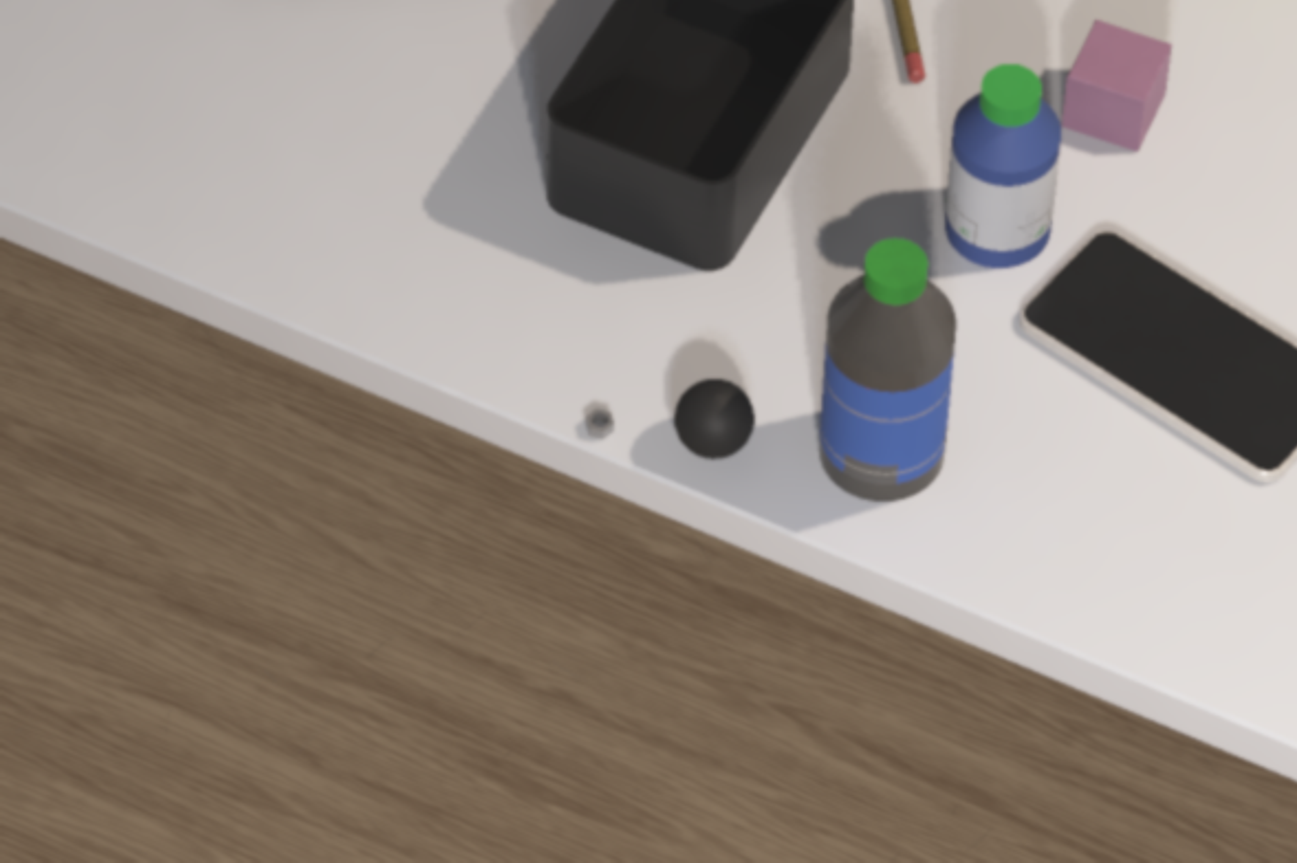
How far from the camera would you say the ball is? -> Approximately 3.12 m.
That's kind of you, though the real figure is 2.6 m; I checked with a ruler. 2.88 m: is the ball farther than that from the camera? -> No.
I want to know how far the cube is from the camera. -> Approximately 2.72 m.
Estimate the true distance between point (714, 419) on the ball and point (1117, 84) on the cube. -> Approximately 0.25 m.
